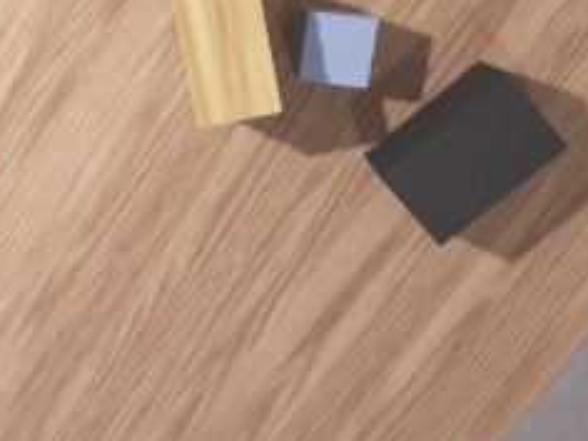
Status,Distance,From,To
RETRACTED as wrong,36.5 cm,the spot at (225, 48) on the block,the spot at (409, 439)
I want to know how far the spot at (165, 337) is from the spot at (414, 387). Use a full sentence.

Taking depth into account, the spot at (165, 337) and the spot at (414, 387) are 13.8 cm apart.

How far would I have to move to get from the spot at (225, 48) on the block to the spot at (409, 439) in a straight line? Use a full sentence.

The 3D distance between the spot at (225, 48) on the block and the spot at (409, 439) comes to 25.3 cm.

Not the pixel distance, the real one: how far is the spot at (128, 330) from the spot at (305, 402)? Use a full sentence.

The distance from the spot at (128, 330) to the spot at (305, 402) is 10.5 cm.

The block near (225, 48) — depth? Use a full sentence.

The z-distance from the camera to the block near (225, 48) is 37.2 cm.

